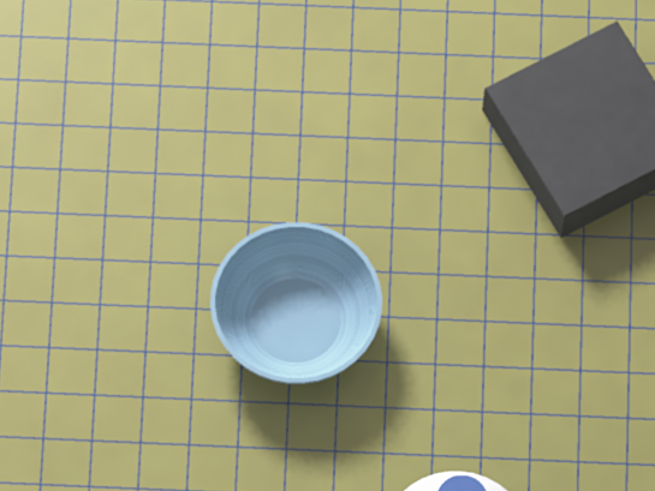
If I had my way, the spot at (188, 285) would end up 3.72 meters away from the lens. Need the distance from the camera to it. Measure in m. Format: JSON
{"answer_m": 3.51}
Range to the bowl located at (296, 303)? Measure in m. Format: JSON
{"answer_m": 3.5}
